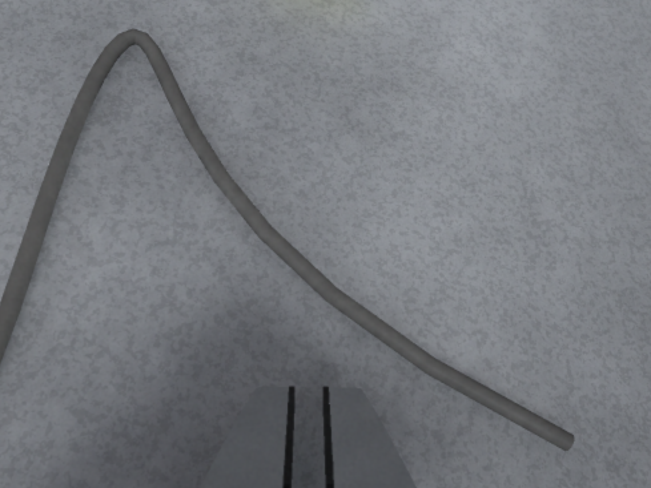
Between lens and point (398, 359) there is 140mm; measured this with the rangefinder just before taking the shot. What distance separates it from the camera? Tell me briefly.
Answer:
Point (398, 359) sits 140mm from the camera.
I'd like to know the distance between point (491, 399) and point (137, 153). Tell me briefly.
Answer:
The 3D distance between point (491, 399) and point (137, 153) comes to 105mm.
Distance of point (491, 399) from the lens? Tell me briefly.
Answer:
The z-distance from the camera to point (491, 399) is 137mm.
